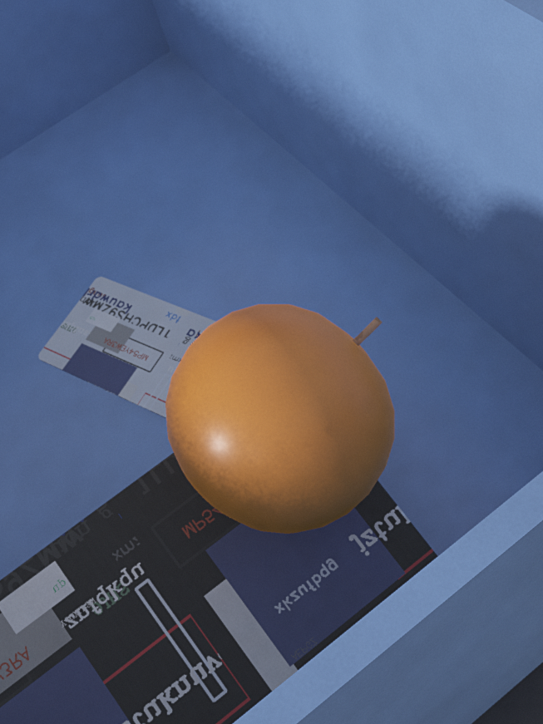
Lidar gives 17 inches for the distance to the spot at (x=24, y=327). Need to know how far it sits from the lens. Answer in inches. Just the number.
17

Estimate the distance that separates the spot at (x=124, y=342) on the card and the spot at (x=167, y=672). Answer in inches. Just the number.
7

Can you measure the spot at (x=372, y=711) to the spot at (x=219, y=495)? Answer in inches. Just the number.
3.2

